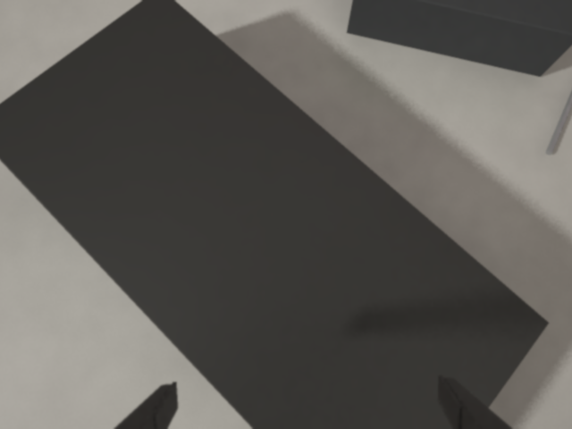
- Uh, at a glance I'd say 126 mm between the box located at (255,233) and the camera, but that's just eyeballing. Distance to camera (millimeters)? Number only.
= 167
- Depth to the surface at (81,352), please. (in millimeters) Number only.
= 198
